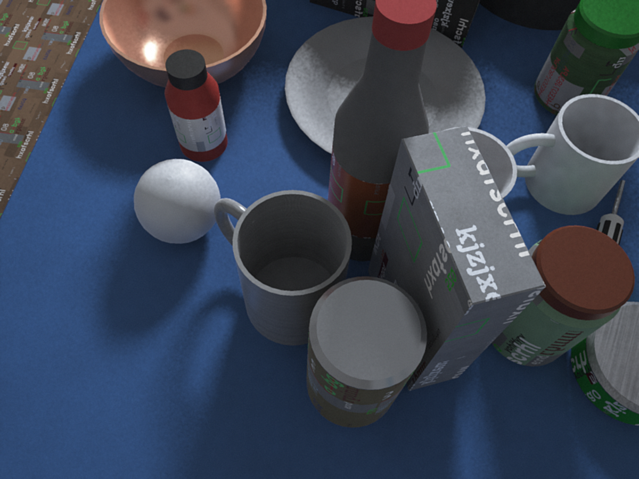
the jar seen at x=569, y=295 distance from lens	34cm
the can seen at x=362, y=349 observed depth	31cm
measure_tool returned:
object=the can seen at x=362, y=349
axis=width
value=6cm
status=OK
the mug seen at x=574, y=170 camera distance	44cm
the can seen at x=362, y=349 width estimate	6cm
